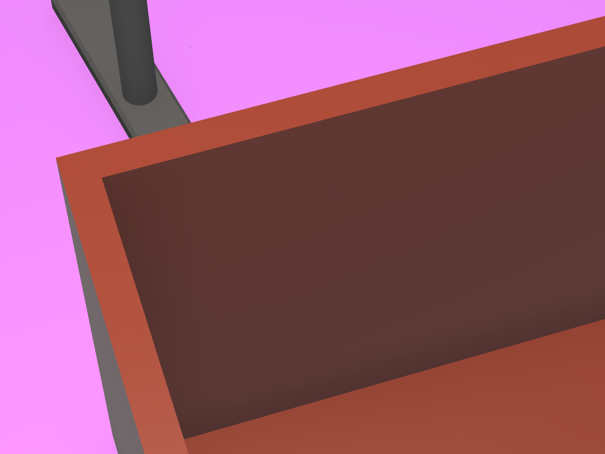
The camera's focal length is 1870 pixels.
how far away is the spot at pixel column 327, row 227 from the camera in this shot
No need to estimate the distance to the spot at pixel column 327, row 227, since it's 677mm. 677mm
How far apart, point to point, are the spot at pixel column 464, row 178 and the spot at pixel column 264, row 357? 119mm
